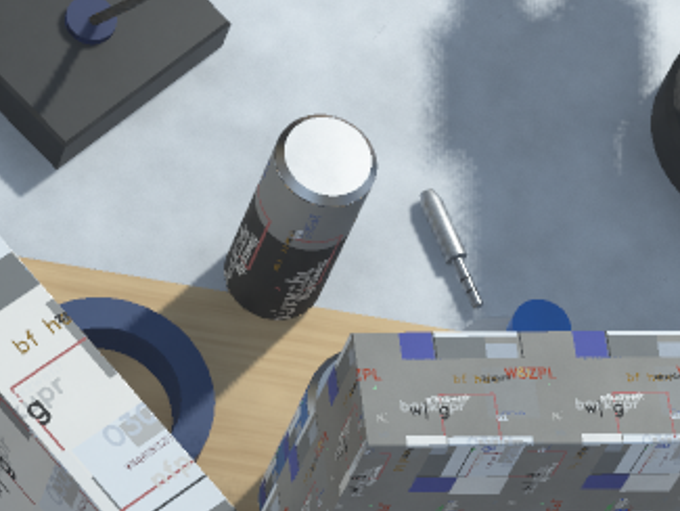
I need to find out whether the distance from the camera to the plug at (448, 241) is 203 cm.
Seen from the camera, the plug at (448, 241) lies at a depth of 262 cm.
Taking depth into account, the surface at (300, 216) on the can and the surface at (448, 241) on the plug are 15 cm apart.
